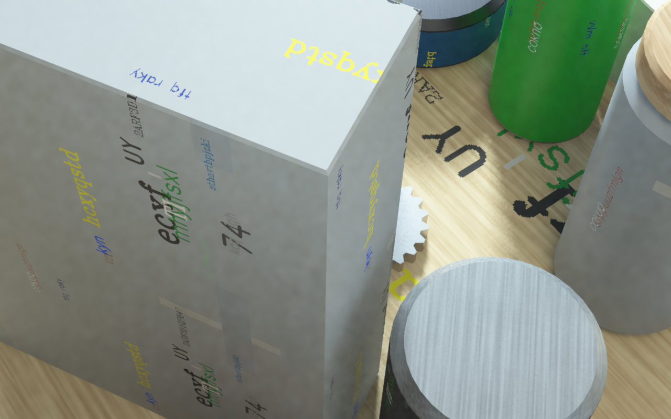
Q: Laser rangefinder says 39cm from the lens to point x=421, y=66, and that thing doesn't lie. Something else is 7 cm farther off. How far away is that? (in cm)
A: 46 cm.
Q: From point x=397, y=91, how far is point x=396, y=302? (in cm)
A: 14.9 cm.
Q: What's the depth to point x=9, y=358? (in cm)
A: 32.8 cm.
